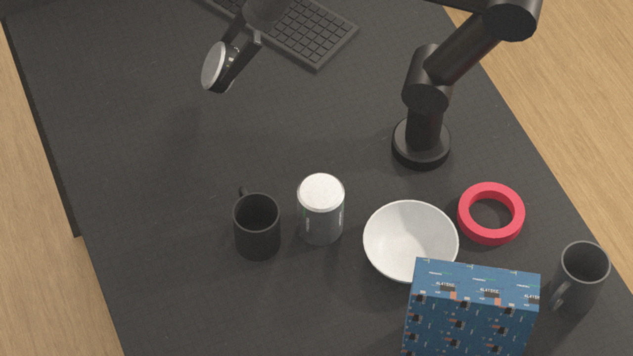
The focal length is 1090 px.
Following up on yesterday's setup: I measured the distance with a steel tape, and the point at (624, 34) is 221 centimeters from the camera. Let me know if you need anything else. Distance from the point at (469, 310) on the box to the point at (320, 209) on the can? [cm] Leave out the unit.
22
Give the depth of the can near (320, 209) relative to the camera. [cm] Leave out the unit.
120
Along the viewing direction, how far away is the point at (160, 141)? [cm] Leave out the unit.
134
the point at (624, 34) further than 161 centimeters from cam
Yes.
